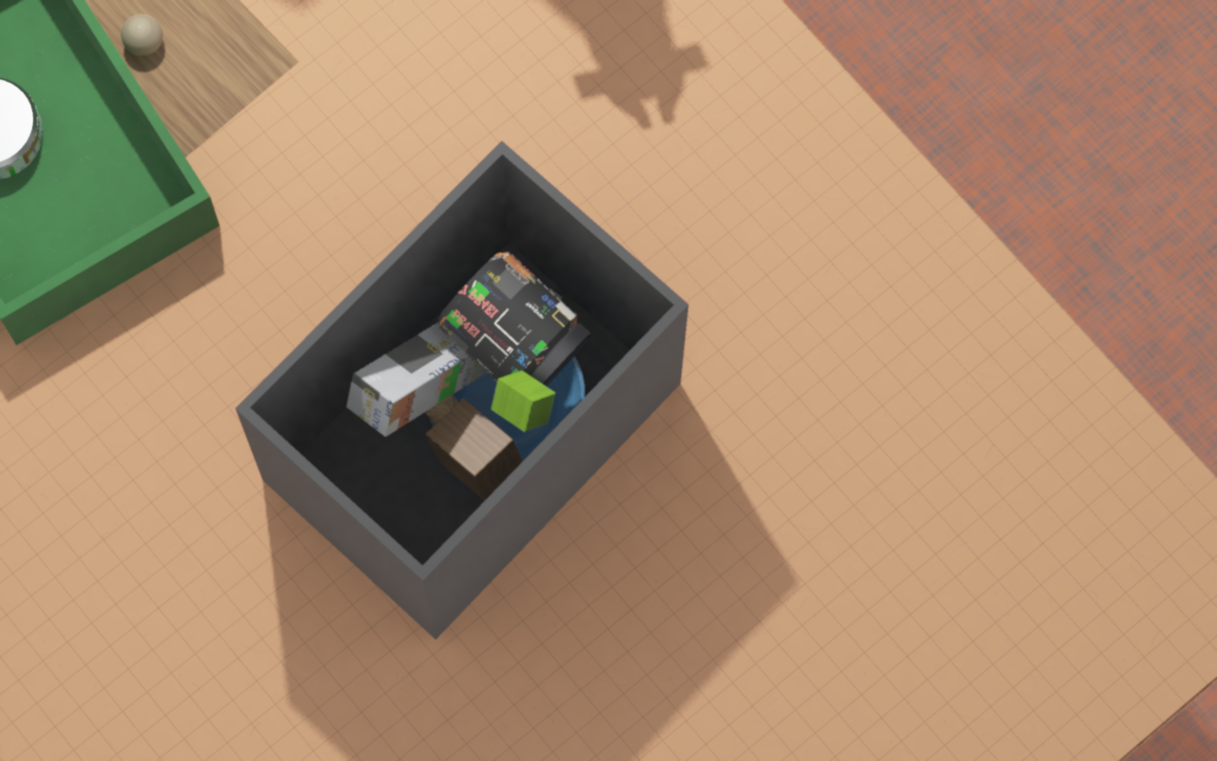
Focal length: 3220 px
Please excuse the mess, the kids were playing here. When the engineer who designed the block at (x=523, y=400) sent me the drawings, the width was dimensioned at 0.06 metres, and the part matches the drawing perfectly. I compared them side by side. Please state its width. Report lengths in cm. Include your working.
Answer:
Real size = 6.0 cm (from the question)
Answer: 6.0 cm
